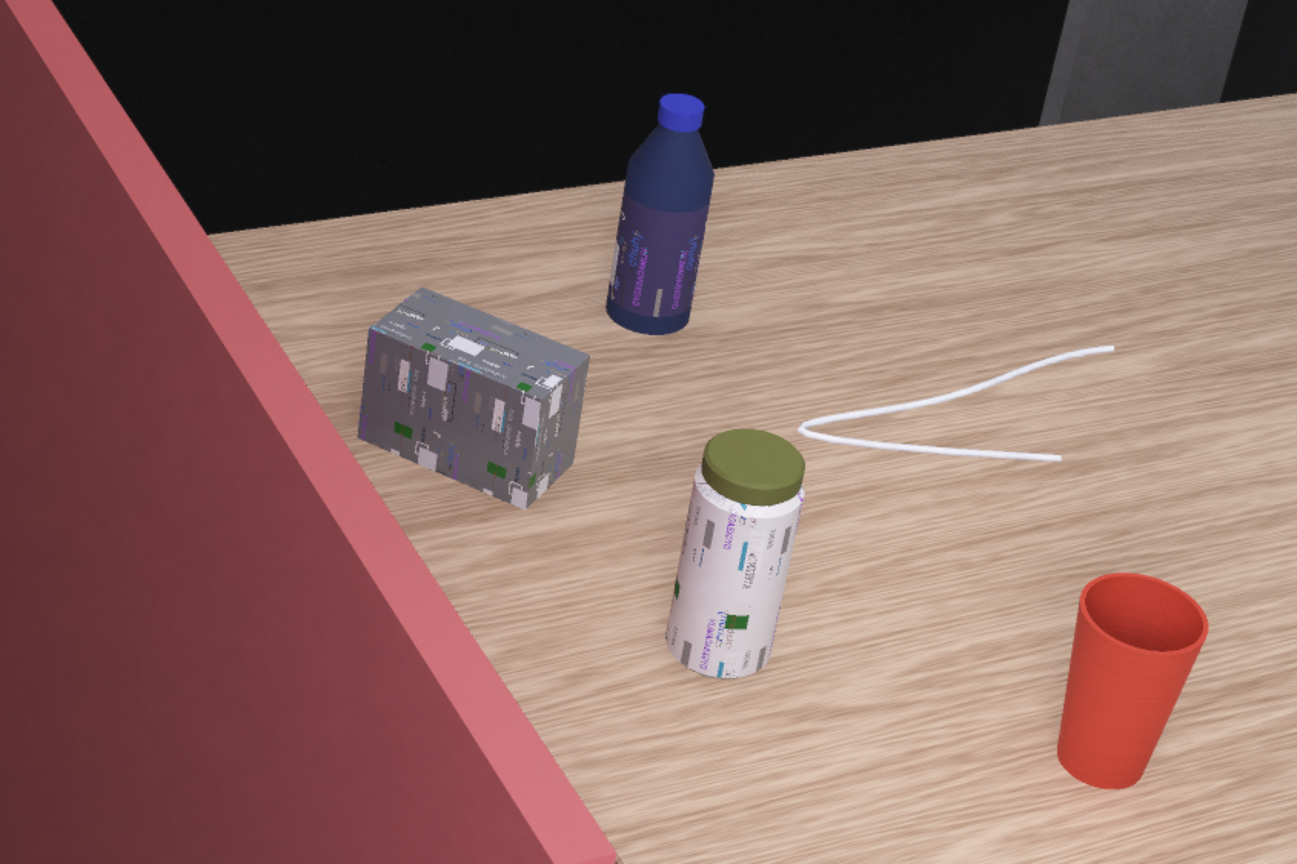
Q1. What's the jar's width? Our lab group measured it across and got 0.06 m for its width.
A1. 0.06 m

